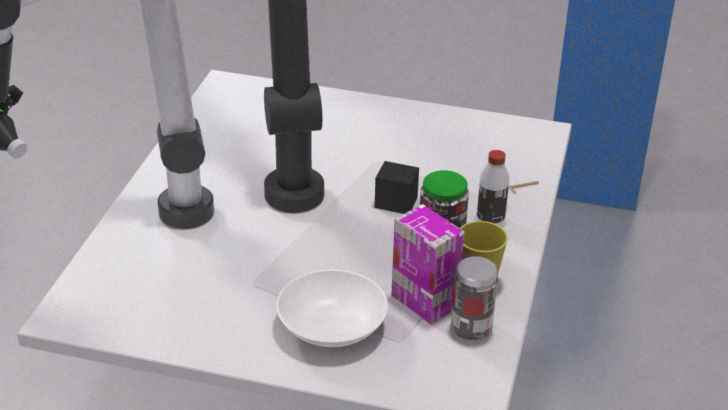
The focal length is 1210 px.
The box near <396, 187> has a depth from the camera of 2.16 m.
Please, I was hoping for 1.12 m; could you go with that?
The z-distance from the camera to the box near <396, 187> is 2.16 m.
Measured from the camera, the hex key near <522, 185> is 2.27 m away.
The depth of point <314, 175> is 2.23 m.
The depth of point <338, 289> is 1.99 m.
